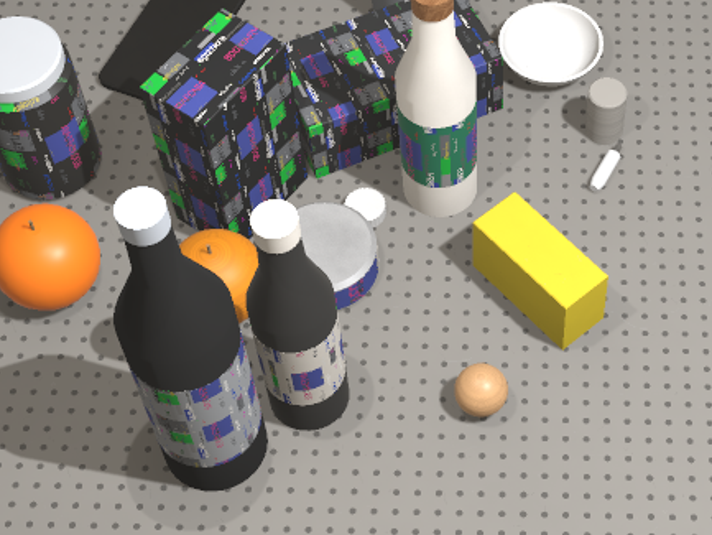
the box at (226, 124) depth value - 116.9 centimeters
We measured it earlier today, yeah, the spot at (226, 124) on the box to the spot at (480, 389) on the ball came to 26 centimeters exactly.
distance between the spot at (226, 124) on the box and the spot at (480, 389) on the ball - 26 centimeters
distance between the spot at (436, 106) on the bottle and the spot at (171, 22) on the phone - 32.8 centimeters
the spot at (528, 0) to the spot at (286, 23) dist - 20.8 centimeters
